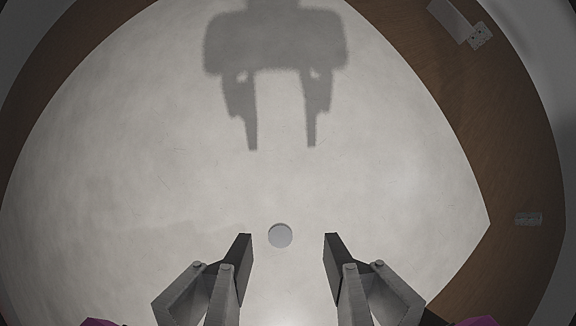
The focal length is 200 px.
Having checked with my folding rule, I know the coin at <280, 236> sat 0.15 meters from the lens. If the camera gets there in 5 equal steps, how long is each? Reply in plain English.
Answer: Going by the figure you gave, it's 0.03 meters.
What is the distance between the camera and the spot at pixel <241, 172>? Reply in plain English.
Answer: 0.158 meters.
